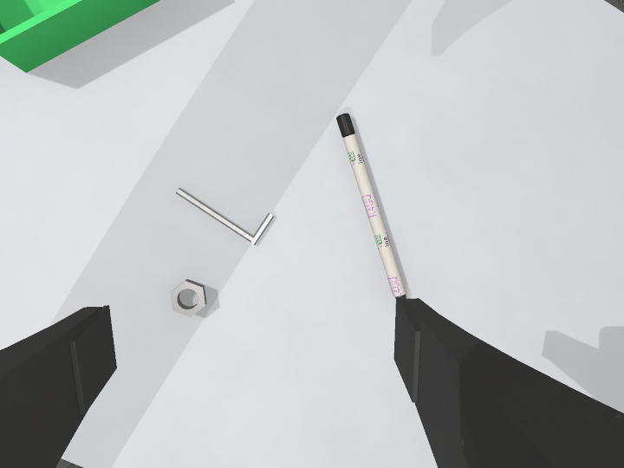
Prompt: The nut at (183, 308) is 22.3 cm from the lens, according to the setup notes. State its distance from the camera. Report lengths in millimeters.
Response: 223 millimetres

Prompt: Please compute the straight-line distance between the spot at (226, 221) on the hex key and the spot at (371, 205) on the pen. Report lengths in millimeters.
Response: 72 millimetres

